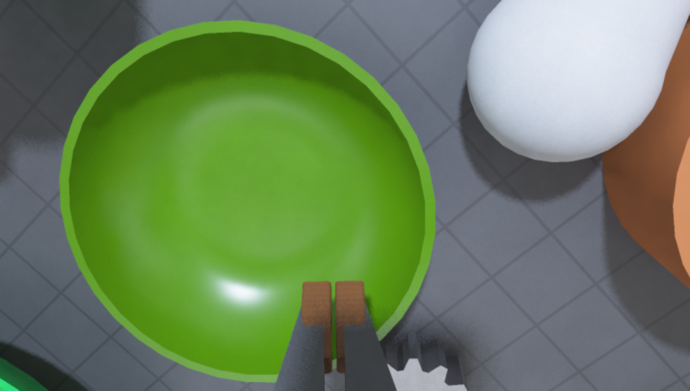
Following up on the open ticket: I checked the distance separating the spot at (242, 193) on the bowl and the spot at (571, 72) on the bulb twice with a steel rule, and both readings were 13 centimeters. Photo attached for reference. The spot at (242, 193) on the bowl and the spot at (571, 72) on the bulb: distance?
13 centimeters
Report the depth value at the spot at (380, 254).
about 20.7 centimeters
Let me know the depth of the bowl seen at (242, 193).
about 21.6 centimeters
